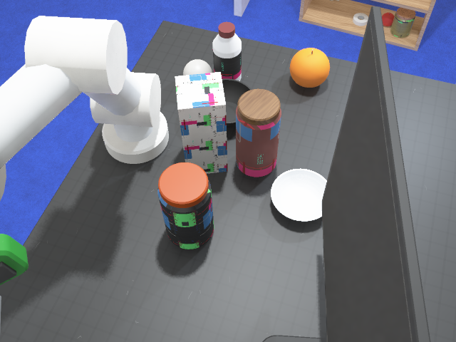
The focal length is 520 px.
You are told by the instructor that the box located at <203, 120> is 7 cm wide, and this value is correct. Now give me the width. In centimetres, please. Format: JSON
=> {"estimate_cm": 7}
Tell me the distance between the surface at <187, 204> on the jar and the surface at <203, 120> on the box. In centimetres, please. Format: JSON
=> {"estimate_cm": 14.6}
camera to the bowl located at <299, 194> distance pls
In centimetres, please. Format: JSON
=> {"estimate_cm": 87.9}
